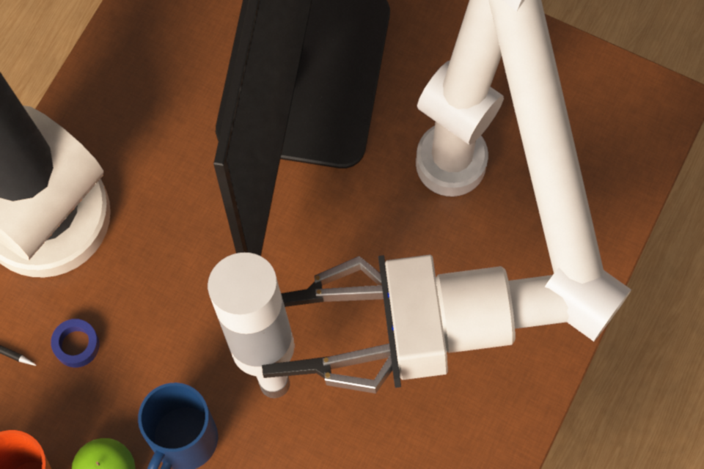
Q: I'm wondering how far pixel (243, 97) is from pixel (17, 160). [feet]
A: 1
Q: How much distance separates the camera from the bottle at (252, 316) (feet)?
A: 4.3
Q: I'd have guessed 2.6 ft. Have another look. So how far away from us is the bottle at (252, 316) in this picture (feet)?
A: 4.3
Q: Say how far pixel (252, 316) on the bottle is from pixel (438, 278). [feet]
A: 0.6
